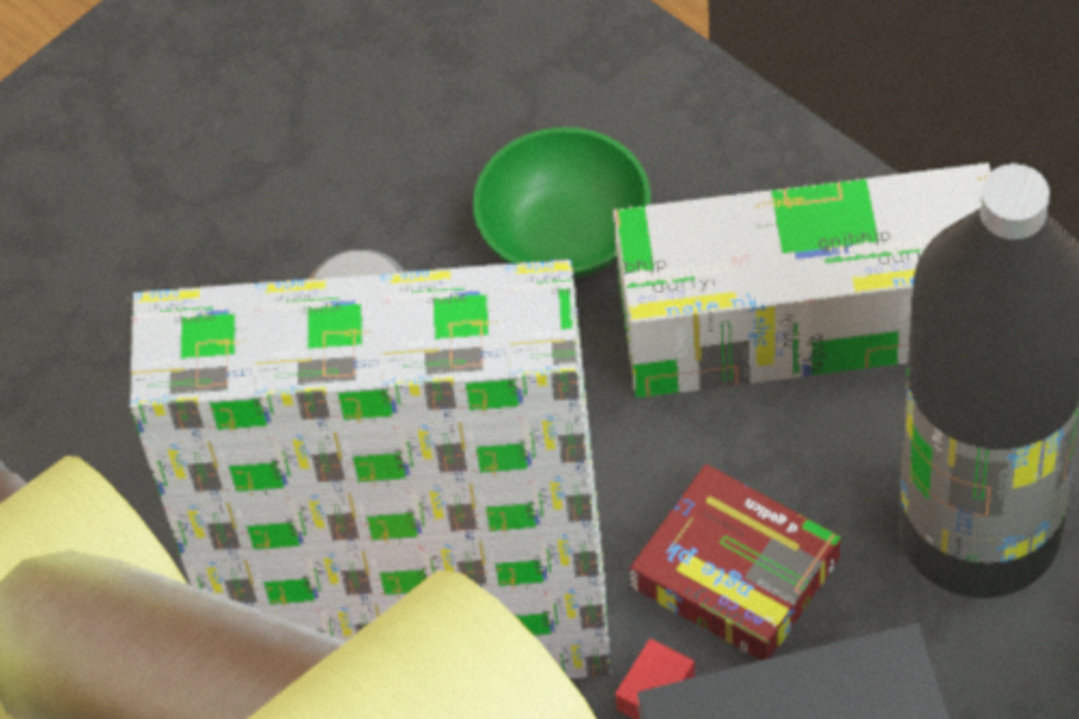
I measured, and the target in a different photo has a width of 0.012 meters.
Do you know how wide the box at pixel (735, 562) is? Just about 0.09 meters.
